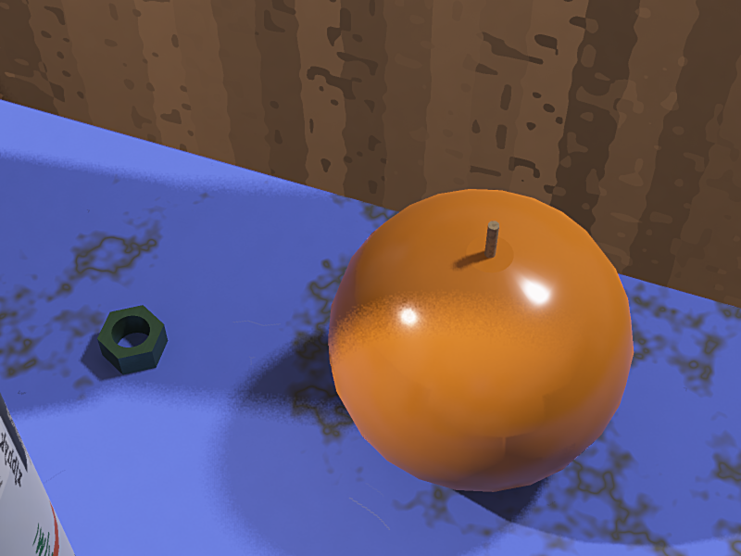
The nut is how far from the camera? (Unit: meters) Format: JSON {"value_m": 0.343}
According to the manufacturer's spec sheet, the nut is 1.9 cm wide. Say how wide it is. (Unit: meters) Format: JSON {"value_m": 0.019}
